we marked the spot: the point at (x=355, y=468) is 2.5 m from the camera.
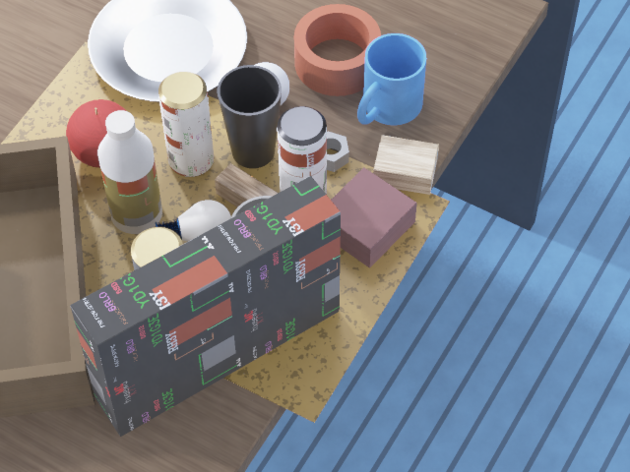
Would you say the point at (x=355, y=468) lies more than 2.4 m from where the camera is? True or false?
True
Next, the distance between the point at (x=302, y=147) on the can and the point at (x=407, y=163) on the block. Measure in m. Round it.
Measured in 3D, the distance from the point at (x=302, y=147) on the can to the point at (x=407, y=163) on the block is 0.2 m.
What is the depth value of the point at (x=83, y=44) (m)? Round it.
The distance between the lens and the point at (x=83, y=44) is 2.1 m.
